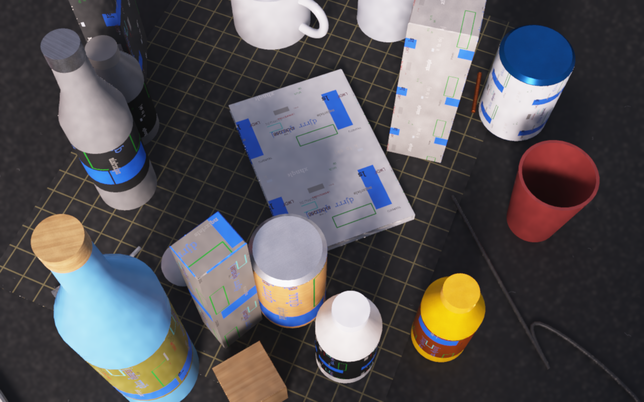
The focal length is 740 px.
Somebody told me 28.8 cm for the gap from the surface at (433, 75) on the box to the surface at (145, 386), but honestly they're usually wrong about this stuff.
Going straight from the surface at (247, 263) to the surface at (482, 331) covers 26.2 cm.
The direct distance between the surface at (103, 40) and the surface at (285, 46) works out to 23.2 cm.
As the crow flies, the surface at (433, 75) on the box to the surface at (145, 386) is 36.1 cm.
